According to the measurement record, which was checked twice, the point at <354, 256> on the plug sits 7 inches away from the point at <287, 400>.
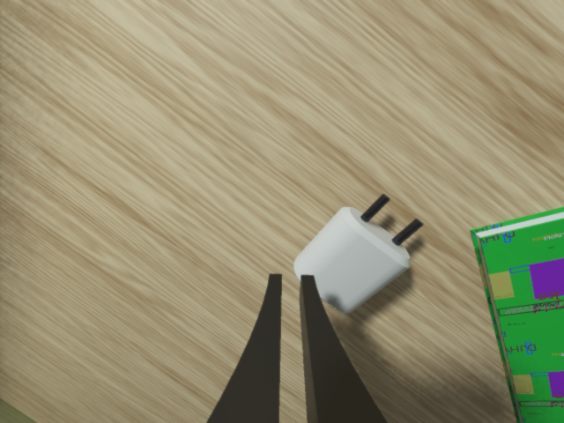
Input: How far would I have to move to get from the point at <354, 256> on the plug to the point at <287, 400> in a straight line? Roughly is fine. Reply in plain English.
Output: Based on your figure, 7 inches.
